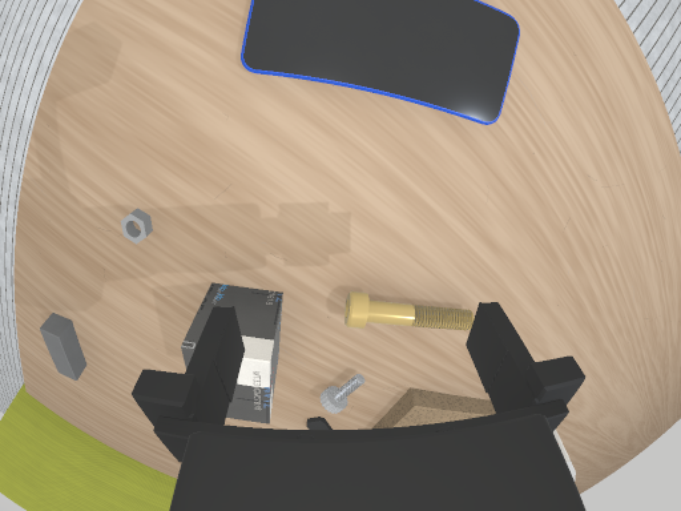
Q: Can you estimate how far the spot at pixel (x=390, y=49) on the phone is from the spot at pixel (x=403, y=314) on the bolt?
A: Around 16.2 centimetres, point to point.
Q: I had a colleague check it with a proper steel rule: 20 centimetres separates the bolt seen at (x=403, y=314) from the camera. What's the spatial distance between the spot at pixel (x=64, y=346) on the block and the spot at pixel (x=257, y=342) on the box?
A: It comes to 21.4 centimetres.
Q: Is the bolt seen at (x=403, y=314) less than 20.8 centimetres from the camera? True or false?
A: true
